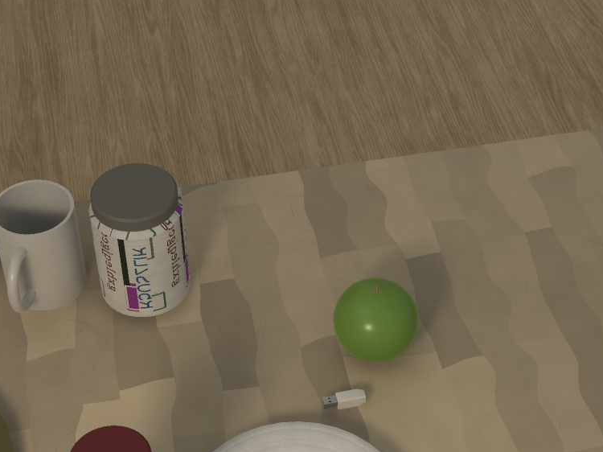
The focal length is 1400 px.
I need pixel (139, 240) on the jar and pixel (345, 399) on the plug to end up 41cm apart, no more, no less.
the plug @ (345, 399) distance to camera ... 118.5cm
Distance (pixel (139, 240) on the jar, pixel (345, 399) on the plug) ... 22.2cm
